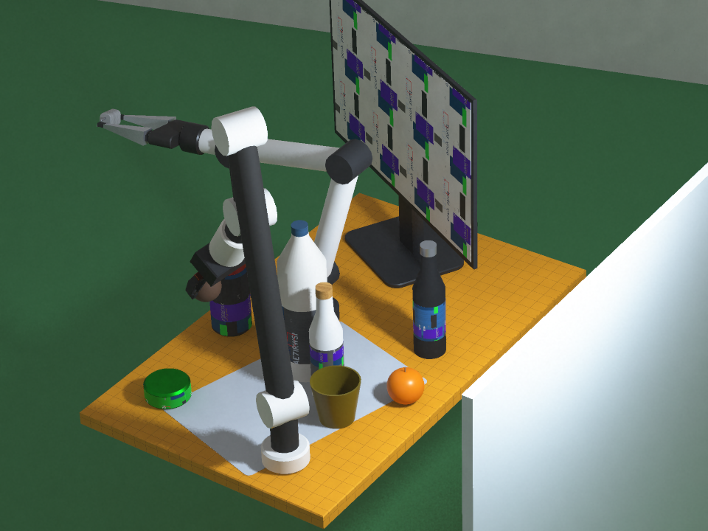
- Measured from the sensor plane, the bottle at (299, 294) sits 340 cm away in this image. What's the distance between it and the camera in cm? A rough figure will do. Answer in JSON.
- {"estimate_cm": 340}
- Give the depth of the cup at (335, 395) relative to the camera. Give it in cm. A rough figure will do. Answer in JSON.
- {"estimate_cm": 334}
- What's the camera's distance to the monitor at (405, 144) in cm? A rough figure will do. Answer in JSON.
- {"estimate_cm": 365}
